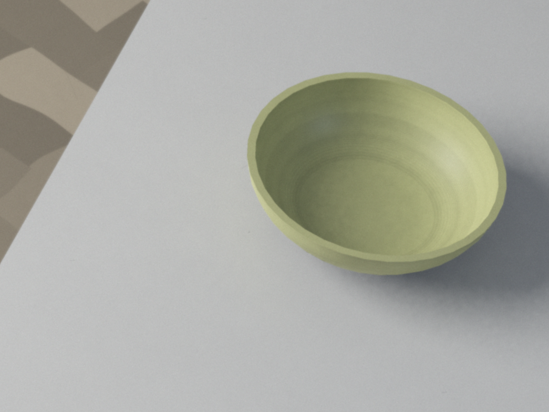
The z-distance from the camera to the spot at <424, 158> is 1203 mm.
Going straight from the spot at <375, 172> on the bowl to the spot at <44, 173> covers 708 mm.
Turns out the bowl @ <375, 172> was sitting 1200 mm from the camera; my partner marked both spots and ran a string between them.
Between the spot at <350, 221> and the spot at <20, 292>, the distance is 126 mm.
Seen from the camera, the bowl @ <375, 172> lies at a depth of 1200 mm.
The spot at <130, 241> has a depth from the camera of 1164 mm.
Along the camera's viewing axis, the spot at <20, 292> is 1140 mm out.
